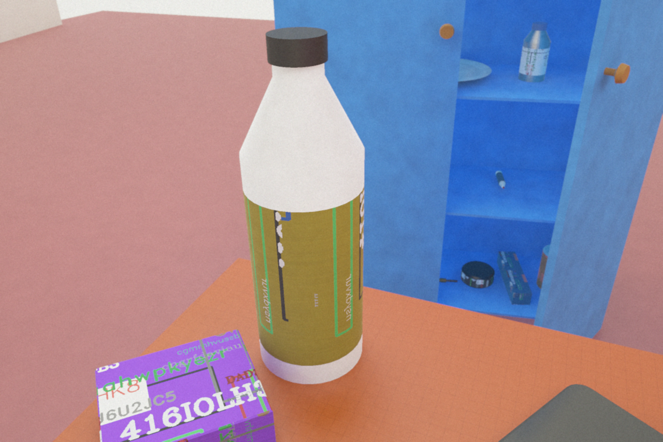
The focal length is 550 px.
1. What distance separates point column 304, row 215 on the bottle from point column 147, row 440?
Approximately 134 mm.
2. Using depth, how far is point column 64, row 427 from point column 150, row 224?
Approximately 800 mm.
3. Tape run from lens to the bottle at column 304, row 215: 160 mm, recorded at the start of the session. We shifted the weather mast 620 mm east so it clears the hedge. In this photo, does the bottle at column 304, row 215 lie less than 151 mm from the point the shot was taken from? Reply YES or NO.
NO.
